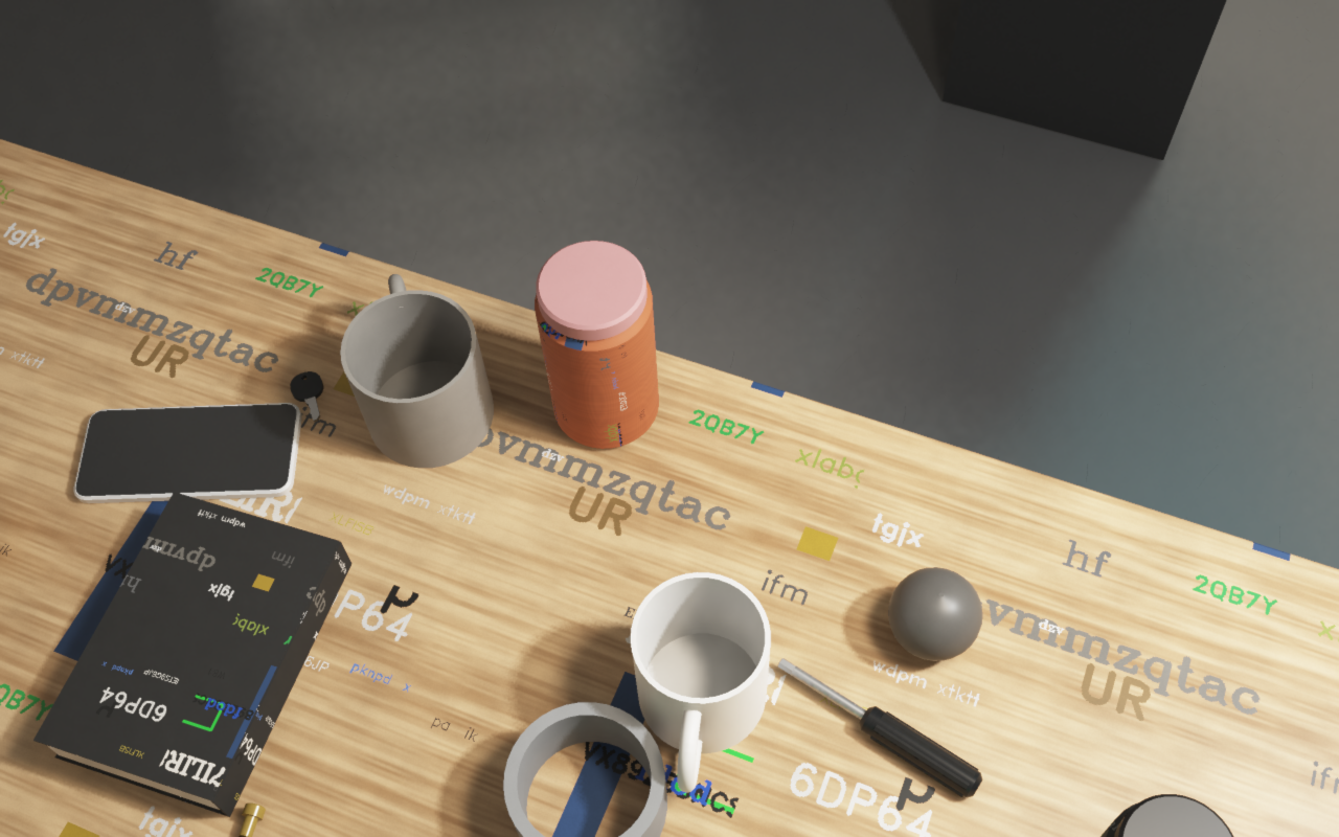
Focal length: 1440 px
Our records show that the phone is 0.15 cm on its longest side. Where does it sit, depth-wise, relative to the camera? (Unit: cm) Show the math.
0.15 cm can't be right, so I'll go by the picture.
Actual span: about 14.8 cm
Edge pixels: (80, 456), (297, 449)
Apparent span = sqrt((297 - 80)^2 + (456 - 449)^2) = 217 px
Depth = focal length * actual span / apparent span = 1440 * 14.8 / 217 = 98.2 cm
